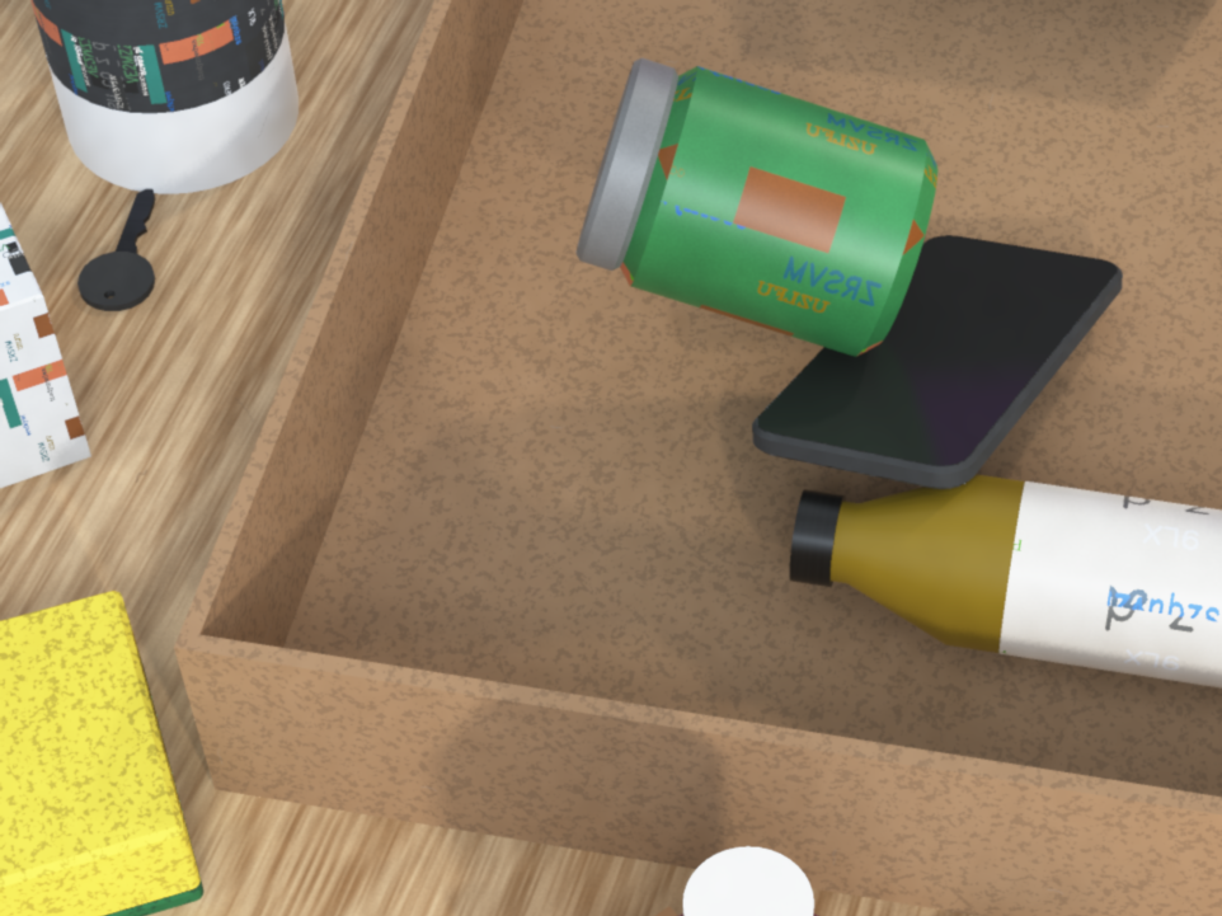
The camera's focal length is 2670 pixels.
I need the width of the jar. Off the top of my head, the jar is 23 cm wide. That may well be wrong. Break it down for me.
Distance from the camera: about 85.8 cm
Edges: (726, 315), (794, 98)
Size in pixels = sqrt((794 - 726)^2 + (315 - 98)^2) = 227 px
True size = distance from the camera * size in pixels / focal length = 85.8 * 227 / 2670 = 7.3 cm
